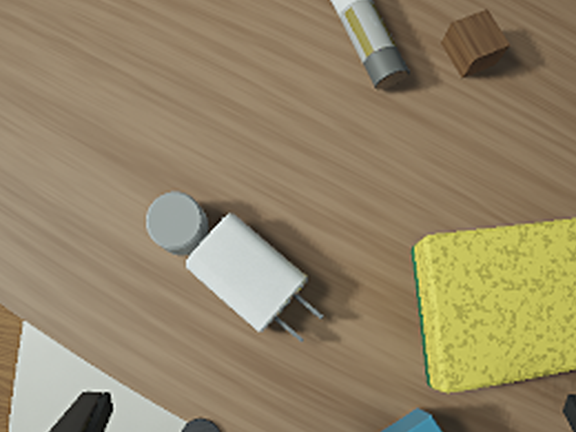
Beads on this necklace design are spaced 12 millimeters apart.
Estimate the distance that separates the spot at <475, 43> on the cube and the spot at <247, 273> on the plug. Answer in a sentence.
The distance from the spot at <475, 43> on the cube to the spot at <247, 273> on the plug is 150 millimeters.
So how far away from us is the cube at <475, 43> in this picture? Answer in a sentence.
The distance from the camera to the cube at <475, 43> is 263 millimeters.
